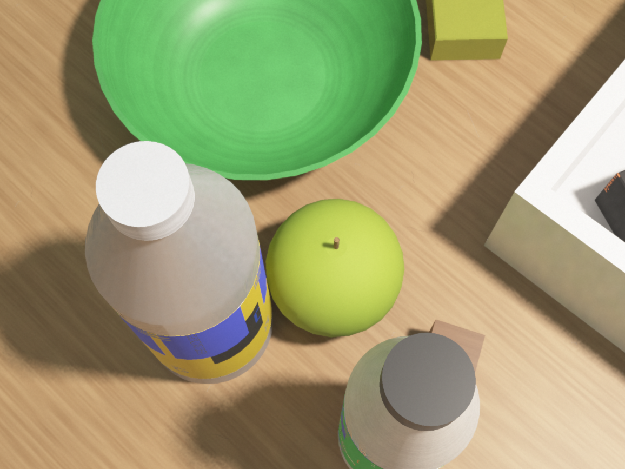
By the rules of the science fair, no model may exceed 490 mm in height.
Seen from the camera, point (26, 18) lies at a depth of 504 mm.
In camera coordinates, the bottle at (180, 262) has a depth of 290 mm.
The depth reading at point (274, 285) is 399 mm.
